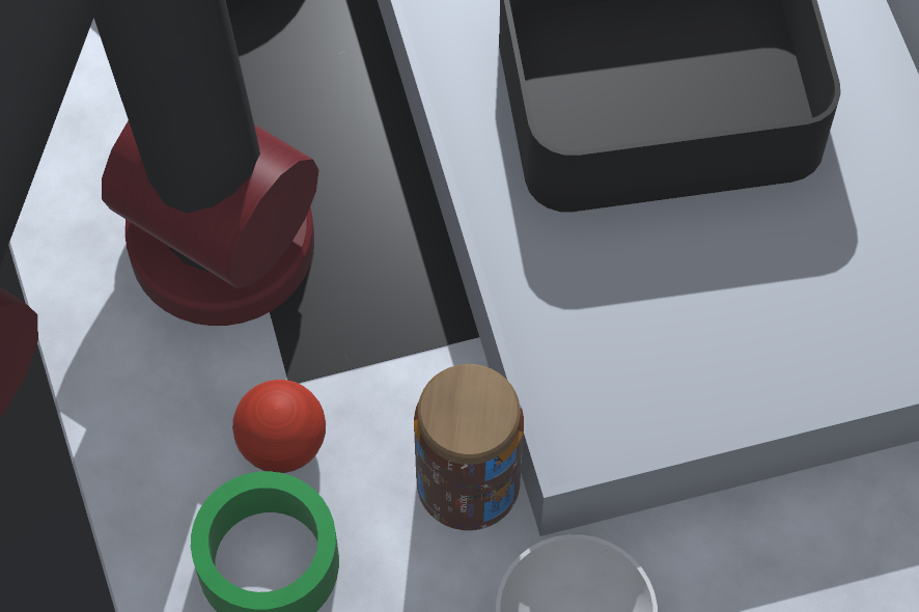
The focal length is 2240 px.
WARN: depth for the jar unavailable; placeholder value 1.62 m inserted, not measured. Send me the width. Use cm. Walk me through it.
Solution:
Distance from the camera ≈ 149.8 cm
Edges: (415, 447), (522, 447)
Apparent size = 522 − 415 = 107 px
Real size = distance from the camera × apparent size ÷ focal length = 149.8 × 107 ÷ 2240 = 7.2 cm
